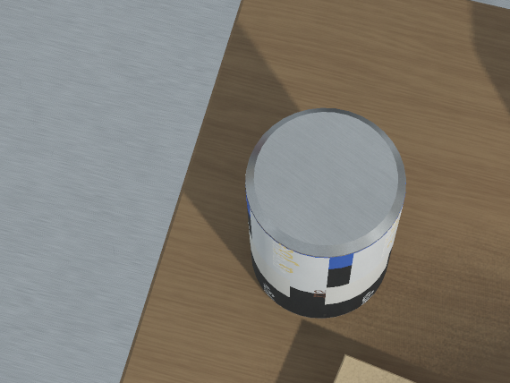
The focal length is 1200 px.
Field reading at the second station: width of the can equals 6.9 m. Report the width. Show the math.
6.9 m can't be right, so I'll go by the picture.
Distance from the camera ≈ 54.8 cm
Endpoints: (248, 213), (400, 213)
Apparent size = 400 - 248 = 152 px
True size = distance from the camera * apparent size / focal length = 54.8 * 152 / 1200 = 6.9 cm
